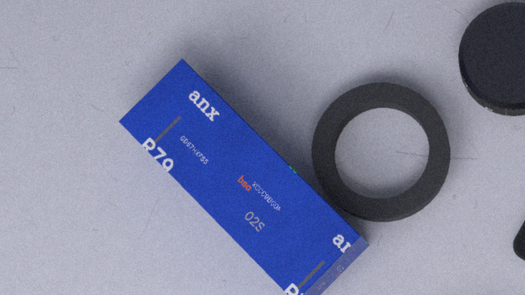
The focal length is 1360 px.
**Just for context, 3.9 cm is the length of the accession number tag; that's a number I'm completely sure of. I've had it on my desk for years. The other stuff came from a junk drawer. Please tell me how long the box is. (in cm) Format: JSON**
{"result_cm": 20.1}

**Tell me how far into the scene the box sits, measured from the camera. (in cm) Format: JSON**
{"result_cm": 101.5}

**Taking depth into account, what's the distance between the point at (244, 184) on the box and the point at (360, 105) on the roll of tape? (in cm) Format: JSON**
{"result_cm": 11.6}

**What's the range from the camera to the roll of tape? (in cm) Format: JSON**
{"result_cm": 106.3}

